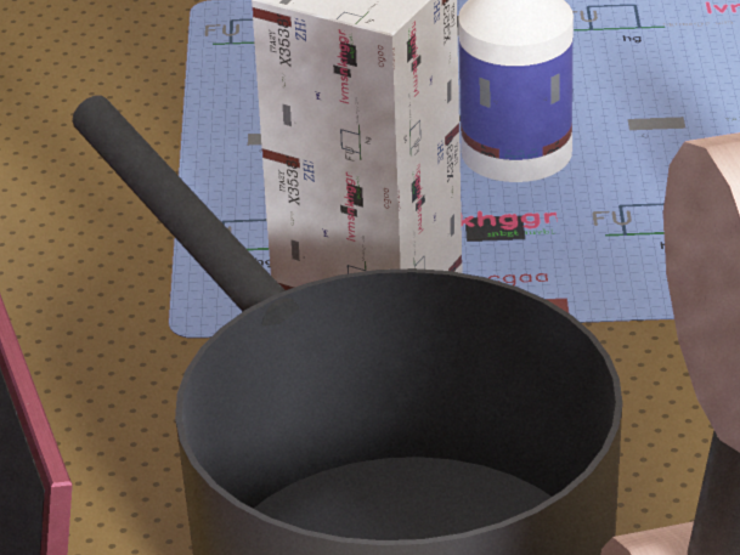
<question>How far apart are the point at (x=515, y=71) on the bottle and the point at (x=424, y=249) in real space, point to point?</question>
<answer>About 16.2 cm, straight-line.</answer>
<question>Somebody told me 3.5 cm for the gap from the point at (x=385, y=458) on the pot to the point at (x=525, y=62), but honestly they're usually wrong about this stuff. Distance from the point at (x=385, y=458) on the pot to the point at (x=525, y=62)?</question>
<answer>Somewhere around 27.3 cm.</answer>
